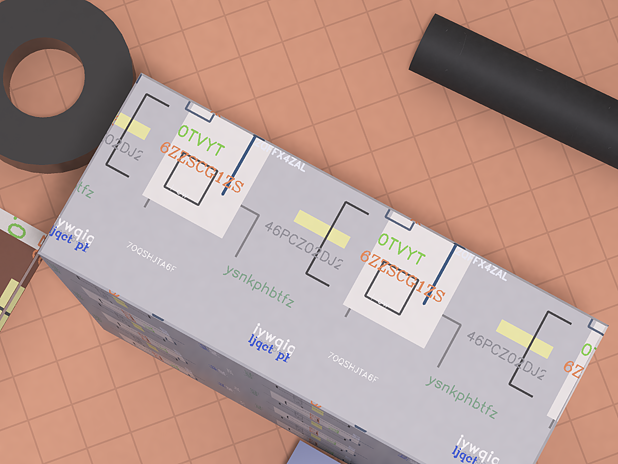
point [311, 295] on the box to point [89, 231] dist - 7 cm
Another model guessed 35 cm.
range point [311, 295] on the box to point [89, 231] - 7 cm
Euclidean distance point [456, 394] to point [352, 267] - 5 cm
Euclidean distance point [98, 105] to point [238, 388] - 15 cm
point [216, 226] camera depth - 63 cm
